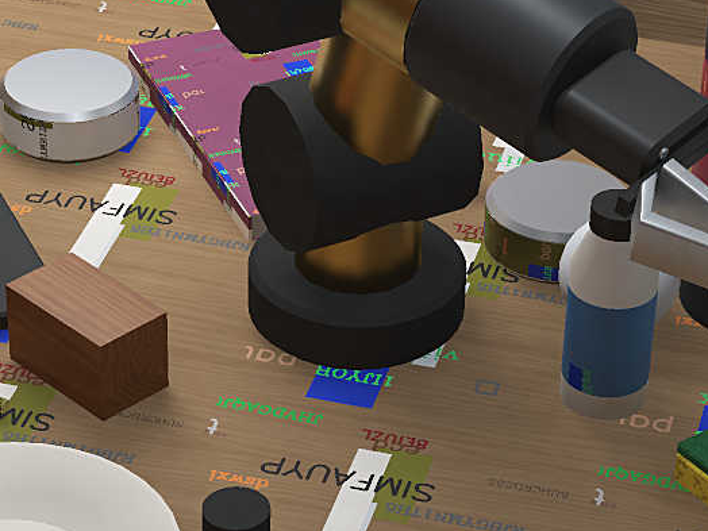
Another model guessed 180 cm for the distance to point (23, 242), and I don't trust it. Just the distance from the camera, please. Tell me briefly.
Approximately 157 cm.
